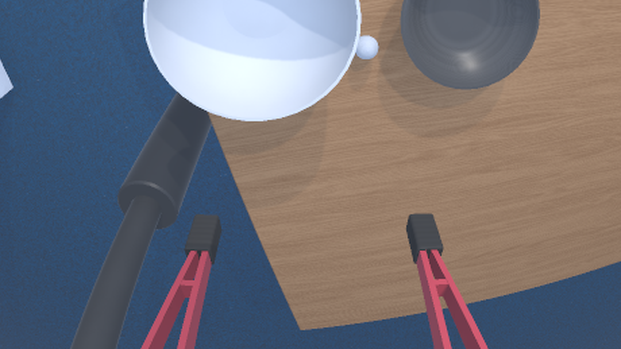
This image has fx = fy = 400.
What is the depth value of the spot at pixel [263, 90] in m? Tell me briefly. I'd say 0.392 m.
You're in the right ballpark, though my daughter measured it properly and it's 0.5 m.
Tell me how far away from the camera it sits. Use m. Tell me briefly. It's 0.5 m away.
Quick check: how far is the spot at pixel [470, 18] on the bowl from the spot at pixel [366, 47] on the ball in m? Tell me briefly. I get 0.153 m.
